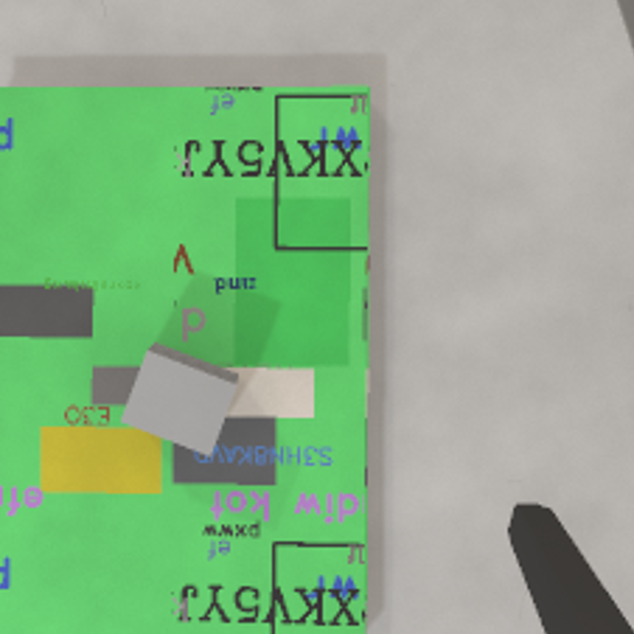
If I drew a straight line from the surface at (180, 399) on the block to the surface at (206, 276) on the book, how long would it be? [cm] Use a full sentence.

Going straight from the surface at (180, 399) on the block to the surface at (206, 276) on the book covers 5 centimeters.

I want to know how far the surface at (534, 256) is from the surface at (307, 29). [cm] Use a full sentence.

The vector from the surface at (534, 256) to the surface at (307, 29) has a length of 12 centimeters.

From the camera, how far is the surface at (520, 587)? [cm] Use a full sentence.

Along the camera's viewing axis, the surface at (520, 587) is 35 centimeters out.

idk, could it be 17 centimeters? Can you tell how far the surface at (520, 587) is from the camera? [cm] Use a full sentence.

The z-distance from the camera to the surface at (520, 587) is 35 centimeters.

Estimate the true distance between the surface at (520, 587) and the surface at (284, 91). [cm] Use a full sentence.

Going straight from the surface at (520, 587) to the surface at (284, 91) covers 21 centimeters.

